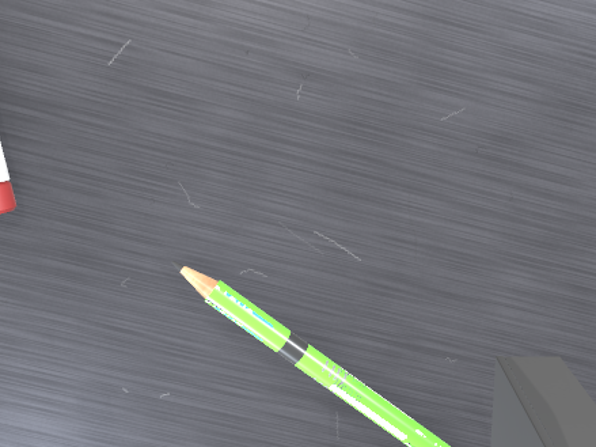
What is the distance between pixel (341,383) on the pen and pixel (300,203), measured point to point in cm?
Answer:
around 5.8 cm
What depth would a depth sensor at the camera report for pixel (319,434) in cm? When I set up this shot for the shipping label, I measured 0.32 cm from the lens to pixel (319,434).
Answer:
I think there's been a mix-up: it looks like 20.2 cm, not 0.32 cm.
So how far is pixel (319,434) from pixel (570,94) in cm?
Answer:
around 13.4 cm
